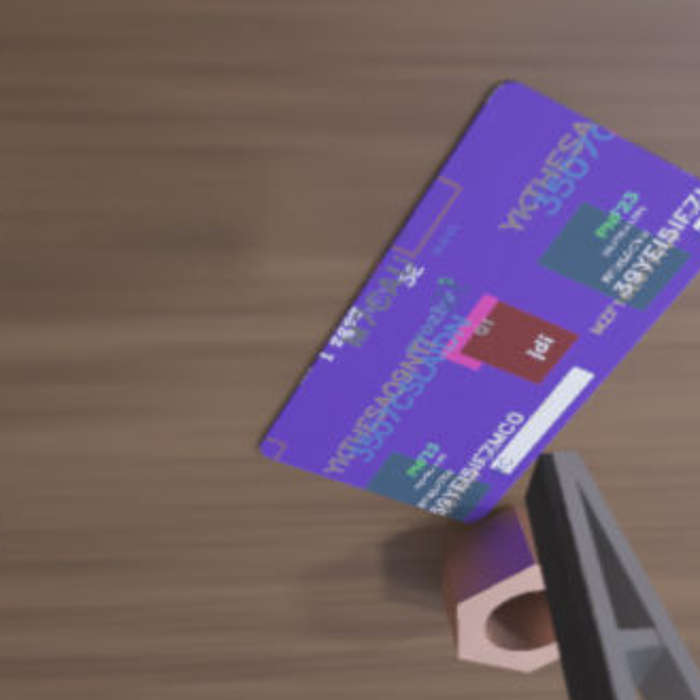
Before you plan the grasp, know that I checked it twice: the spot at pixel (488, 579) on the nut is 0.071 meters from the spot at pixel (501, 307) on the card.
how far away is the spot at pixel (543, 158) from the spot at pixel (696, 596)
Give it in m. 0.154
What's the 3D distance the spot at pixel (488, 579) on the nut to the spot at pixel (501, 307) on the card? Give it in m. 0.071
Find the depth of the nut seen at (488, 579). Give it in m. 0.246
